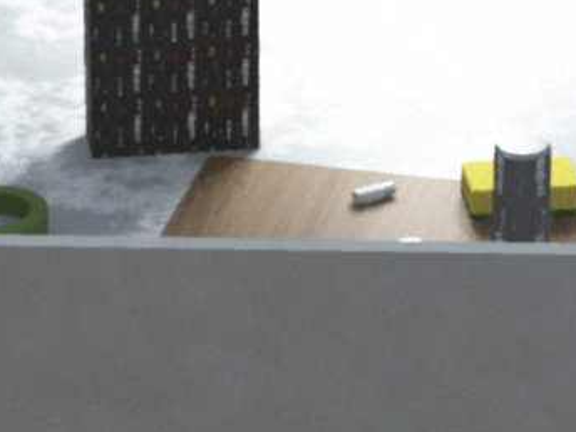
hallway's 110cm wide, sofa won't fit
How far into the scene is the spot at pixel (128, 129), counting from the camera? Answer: Roughly 438cm.
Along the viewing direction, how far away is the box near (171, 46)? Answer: Roughly 435cm.
